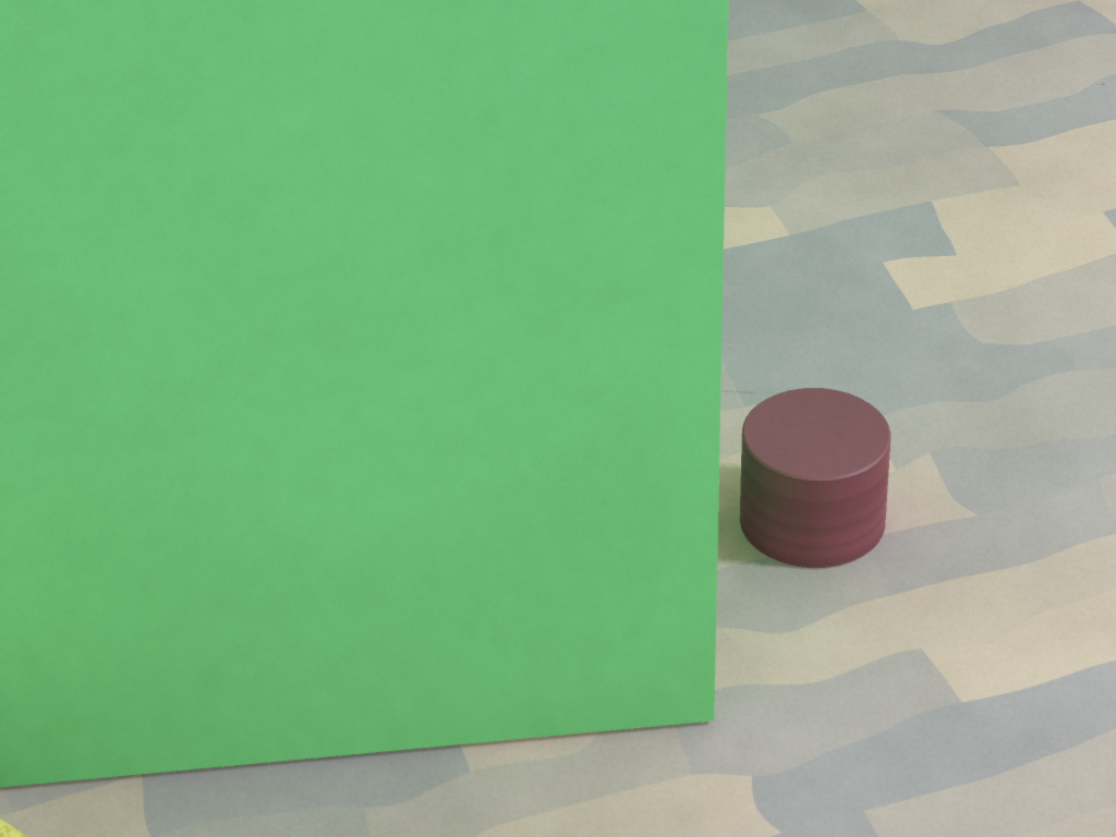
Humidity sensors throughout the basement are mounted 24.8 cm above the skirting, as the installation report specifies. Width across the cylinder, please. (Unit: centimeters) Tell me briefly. About 3.2 cm.
